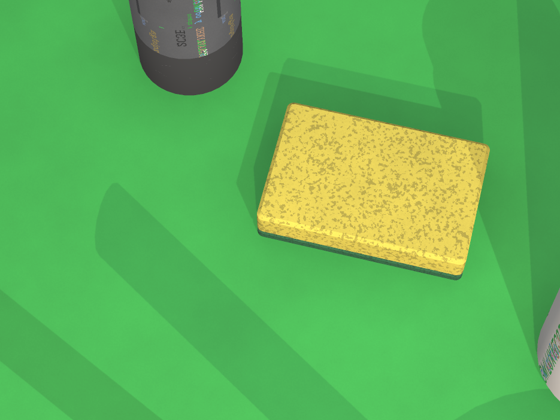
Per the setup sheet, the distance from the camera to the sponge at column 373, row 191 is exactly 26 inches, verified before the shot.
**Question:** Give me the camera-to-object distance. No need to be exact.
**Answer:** 26 inches.

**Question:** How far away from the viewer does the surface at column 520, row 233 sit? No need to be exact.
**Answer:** 27 inches.

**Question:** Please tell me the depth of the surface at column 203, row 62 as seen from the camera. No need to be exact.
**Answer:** 27 inches.

